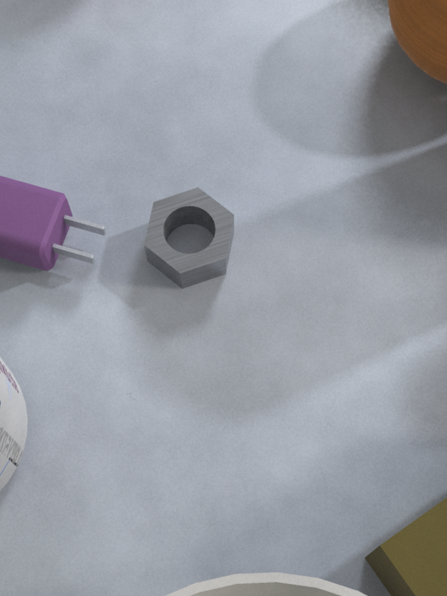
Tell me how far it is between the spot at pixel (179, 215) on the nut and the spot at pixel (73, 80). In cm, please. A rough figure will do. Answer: 8 centimeters
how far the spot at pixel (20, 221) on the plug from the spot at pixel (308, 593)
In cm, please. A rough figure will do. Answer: 17 centimeters
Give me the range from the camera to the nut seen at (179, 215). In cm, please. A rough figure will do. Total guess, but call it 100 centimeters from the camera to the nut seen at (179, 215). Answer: 40 centimeters
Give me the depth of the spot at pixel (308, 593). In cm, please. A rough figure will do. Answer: 32 centimeters
